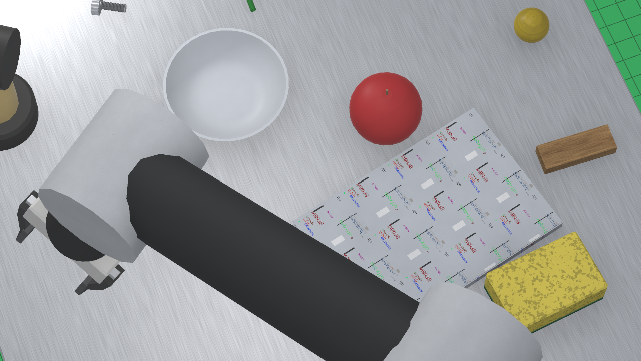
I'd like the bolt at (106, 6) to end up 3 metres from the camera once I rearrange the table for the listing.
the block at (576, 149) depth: 2.2 metres
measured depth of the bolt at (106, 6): 2.26 metres
